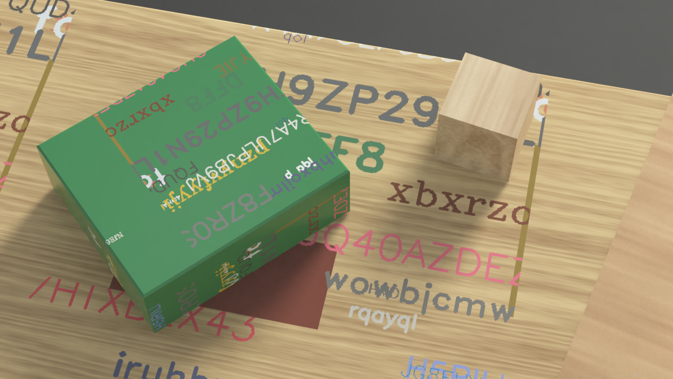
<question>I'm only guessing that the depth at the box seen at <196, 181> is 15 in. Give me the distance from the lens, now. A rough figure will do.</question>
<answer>17 in.</answer>
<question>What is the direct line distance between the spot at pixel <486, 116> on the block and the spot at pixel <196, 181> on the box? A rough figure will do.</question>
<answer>4 in.</answer>
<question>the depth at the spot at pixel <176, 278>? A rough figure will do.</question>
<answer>16 in.</answer>
